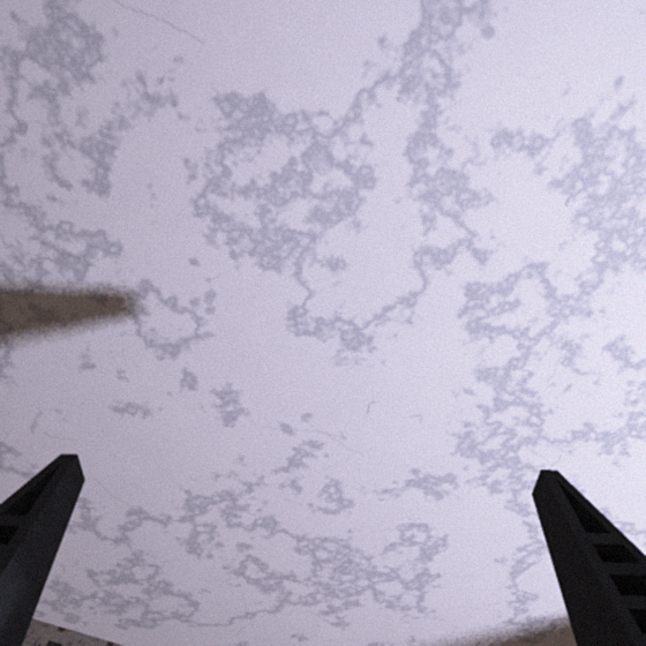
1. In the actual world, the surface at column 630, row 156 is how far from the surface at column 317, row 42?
10.7 centimeters
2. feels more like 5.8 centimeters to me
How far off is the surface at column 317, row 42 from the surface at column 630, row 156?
10.7 centimeters
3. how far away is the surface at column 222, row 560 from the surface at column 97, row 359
14.5 centimeters
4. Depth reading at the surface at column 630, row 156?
17.9 centimeters
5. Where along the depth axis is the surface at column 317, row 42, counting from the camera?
16.1 centimeters
